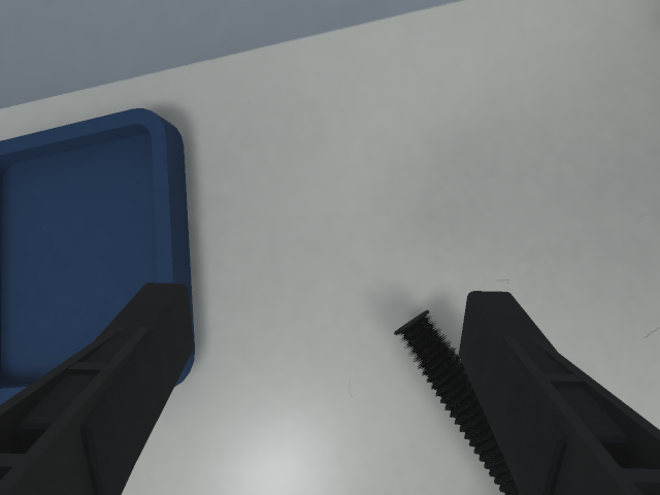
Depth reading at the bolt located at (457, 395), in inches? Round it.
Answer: 6
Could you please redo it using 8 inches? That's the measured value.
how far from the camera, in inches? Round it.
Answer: 8
